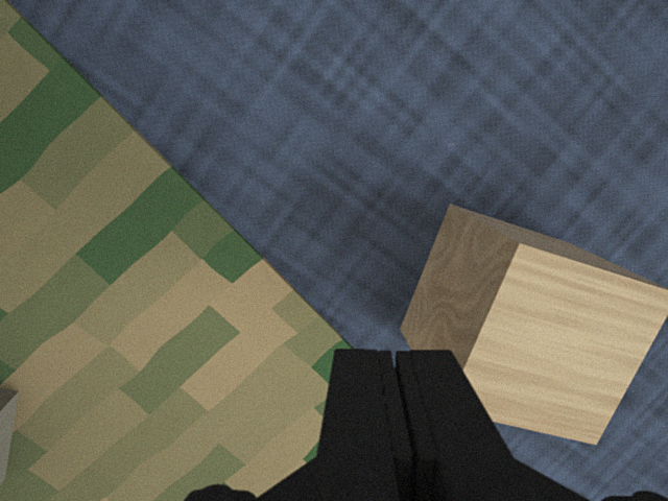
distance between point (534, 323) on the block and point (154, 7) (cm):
11.6
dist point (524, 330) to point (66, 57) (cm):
12.7
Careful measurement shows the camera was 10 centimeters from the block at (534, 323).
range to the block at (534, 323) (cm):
10
